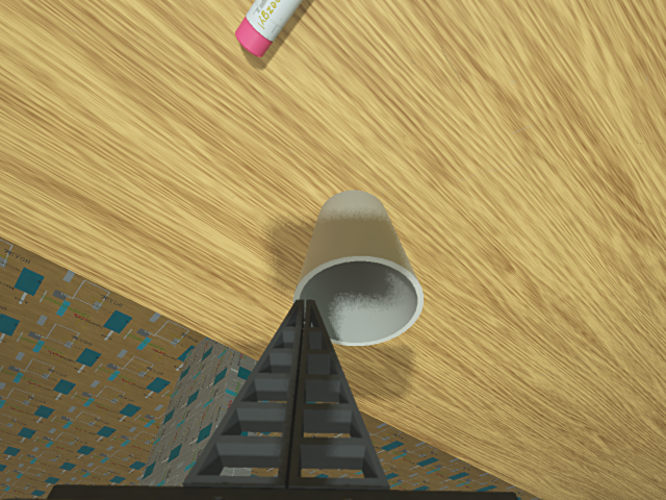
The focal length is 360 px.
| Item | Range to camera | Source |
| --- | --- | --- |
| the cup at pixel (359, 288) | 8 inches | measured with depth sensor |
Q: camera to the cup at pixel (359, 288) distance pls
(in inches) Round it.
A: 8 inches.
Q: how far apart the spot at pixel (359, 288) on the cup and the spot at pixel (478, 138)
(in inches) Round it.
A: 4 inches.
